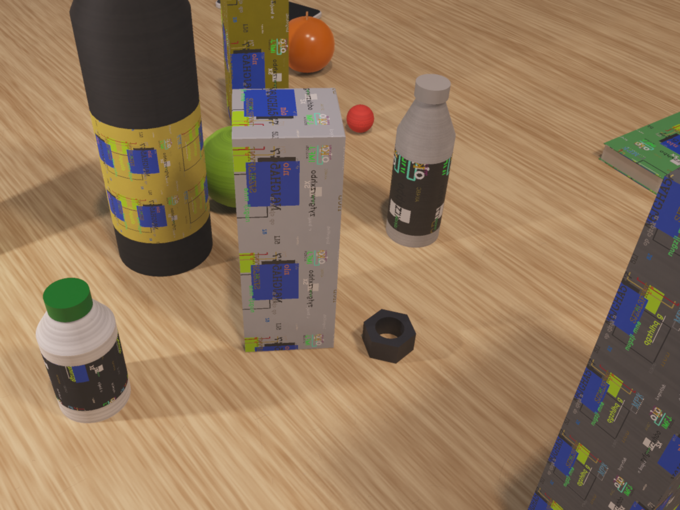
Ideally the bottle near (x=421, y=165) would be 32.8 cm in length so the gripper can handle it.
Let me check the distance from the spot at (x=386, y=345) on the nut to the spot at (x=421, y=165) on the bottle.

Somewhere around 16.8 cm.

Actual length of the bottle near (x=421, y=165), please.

It measures roughly 16.8 cm.

